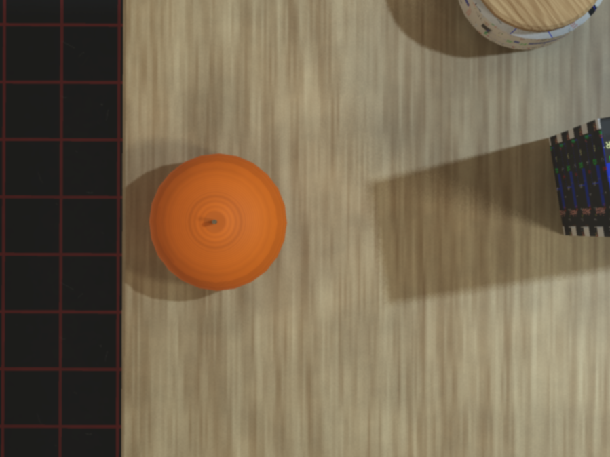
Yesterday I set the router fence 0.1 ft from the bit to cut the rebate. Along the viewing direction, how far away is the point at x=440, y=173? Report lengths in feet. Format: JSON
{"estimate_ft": 4.1}

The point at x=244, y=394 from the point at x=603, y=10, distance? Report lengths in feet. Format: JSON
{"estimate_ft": 1.1}

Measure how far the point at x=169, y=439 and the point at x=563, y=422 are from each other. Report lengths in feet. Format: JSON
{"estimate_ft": 0.8}

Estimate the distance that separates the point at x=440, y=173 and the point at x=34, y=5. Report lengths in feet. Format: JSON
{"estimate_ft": 2.7}

